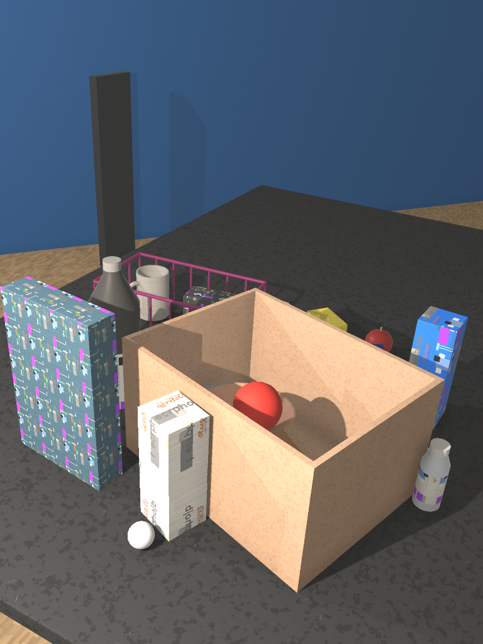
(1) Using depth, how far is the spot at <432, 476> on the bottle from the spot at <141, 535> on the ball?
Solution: Roughly 44.8cm.
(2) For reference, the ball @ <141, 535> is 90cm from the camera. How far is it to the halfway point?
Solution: 45cm.
